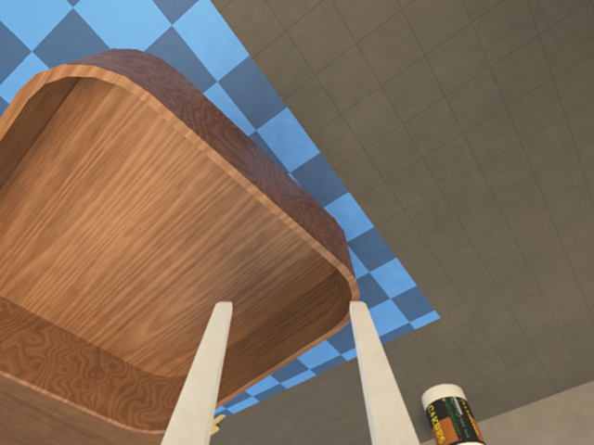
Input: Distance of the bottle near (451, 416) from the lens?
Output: 389 millimeters
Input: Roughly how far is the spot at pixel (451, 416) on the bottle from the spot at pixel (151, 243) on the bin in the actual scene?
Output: 351 millimeters
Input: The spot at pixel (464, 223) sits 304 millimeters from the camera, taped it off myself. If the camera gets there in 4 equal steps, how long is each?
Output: 76 millimeters
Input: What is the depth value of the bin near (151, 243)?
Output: 302 millimeters
